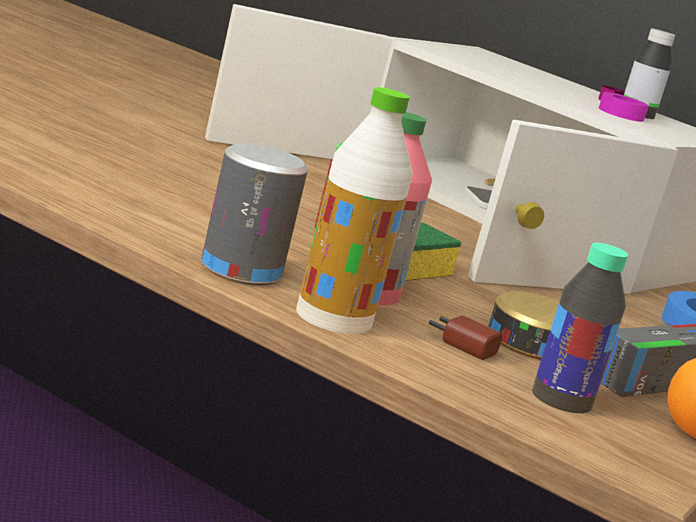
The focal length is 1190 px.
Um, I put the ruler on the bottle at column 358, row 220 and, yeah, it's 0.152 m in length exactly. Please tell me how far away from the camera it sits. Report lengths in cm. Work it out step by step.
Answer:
Actual size: about 15.2 cm (as stated)
Opposite edges: (331, 330), (392, 90)
Size in pixels = sqrt((392 - 331)^2 + (330 - 90)^2) = 248 px
Depth = focal length * actual size / size in pixels = 1190 * 15.2 / 248 = 72.9 cm
